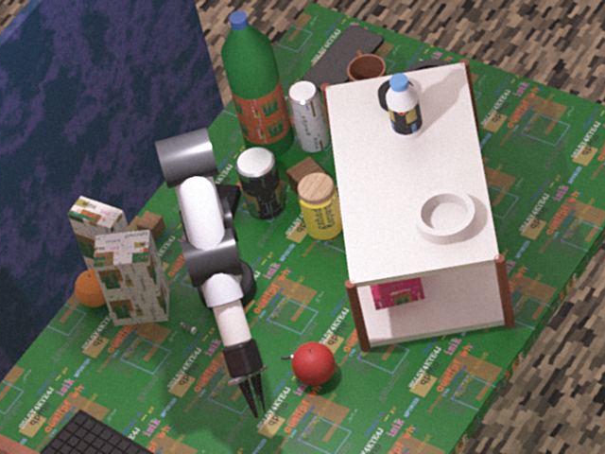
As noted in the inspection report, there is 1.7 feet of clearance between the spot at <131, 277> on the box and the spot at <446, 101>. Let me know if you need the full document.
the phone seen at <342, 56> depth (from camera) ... 12.4 feet.
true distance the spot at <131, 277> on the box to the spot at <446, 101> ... 1.7 feet.
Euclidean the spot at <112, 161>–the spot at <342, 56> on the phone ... 1.6 feet.
